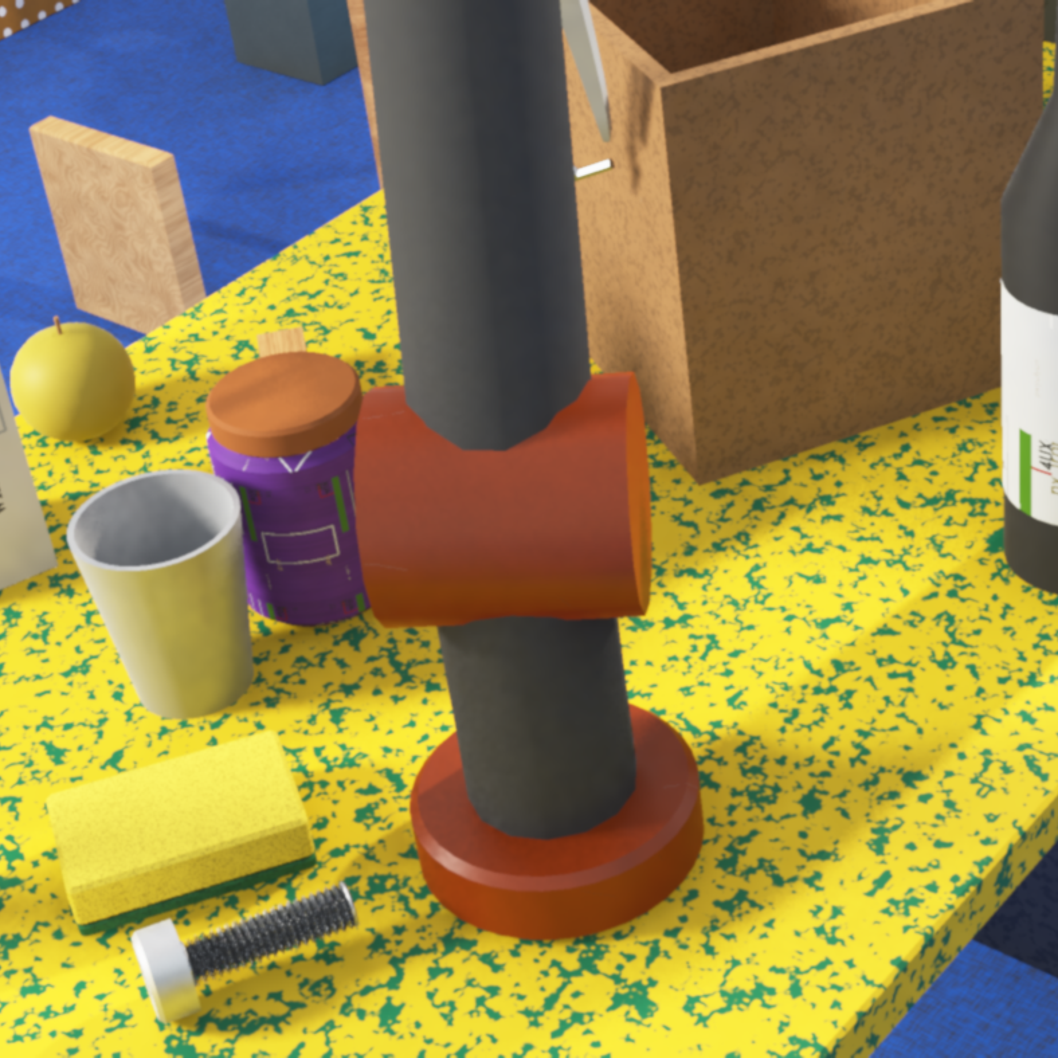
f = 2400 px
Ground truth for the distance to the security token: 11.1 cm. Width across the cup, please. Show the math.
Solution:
Depth ≈ 106.6 cm
Endpoints: (95, 601), (246, 588)
Size in the image = √((246 − 95)² + (601 − 588)²) = 152 px
True size = depth × size in the image / focal length = 106.6 × 152 / 2400 = 6.8 cm
